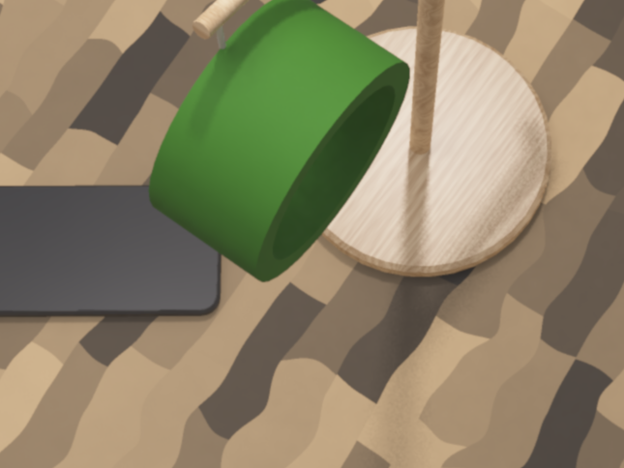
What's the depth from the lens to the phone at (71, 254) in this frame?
About 97.6 centimeters from the camera.

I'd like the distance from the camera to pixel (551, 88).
It's roughly 100.8 centimeters from the lens.

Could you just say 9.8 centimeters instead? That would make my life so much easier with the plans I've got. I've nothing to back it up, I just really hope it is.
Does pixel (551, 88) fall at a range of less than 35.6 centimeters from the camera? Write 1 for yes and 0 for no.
0

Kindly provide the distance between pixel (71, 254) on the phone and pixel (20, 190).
Somewhere around 5 centimeters.

